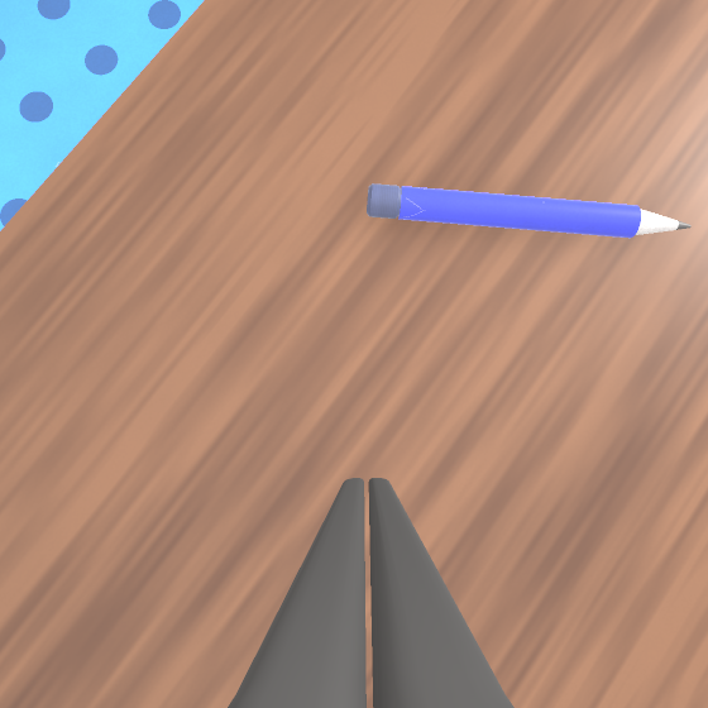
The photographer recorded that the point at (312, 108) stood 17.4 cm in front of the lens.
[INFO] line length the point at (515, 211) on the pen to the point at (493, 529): 8.9 cm
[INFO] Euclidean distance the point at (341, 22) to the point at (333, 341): 10.2 cm
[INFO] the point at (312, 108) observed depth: 17.4 cm
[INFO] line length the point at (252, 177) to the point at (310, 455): 8.4 cm
